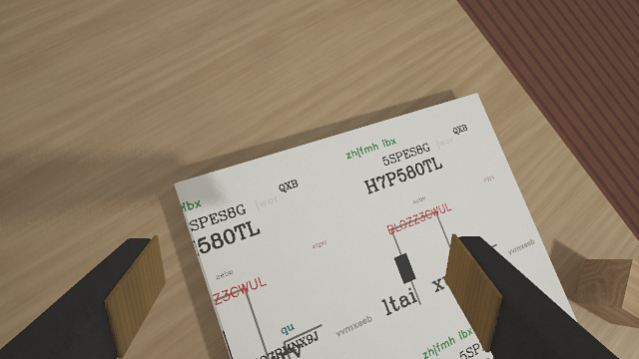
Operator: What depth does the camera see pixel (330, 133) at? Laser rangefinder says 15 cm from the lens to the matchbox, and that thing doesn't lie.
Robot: 19.4 cm
